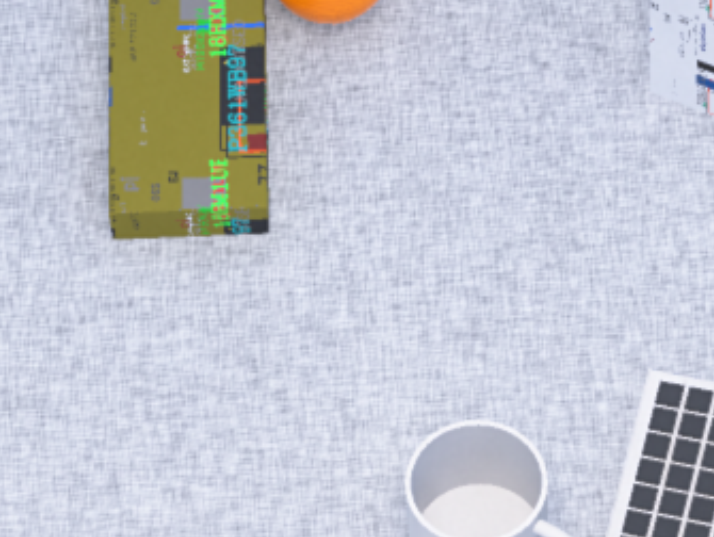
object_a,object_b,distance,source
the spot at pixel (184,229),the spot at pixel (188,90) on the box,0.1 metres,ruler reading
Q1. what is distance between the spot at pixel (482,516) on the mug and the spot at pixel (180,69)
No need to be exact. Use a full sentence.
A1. A straight line from the spot at pixel (482,516) on the mug to the spot at pixel (180,69) would be 0.4 metres long.

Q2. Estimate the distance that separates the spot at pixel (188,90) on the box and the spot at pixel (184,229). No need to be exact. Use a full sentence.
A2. The straight-line distance between the spot at pixel (188,90) on the box and the spot at pixel (184,229) is 0.1 metres.

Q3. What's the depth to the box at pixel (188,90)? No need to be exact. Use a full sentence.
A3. The box at pixel (188,90) is at a depth of 3.9 metres.

